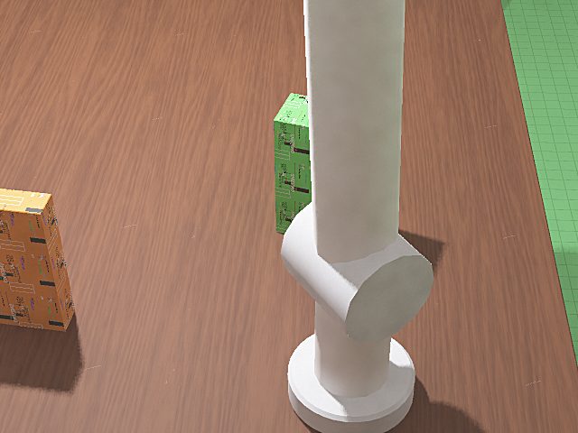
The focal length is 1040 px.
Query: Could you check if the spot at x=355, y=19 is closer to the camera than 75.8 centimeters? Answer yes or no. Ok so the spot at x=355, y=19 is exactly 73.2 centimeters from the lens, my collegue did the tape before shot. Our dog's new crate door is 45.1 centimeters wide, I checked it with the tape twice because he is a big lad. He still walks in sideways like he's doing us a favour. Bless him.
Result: yes
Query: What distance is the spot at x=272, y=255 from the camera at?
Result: 121 centimeters
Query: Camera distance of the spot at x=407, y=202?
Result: 128.2 centimeters
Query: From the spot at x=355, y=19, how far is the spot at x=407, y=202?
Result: 57.2 centimeters
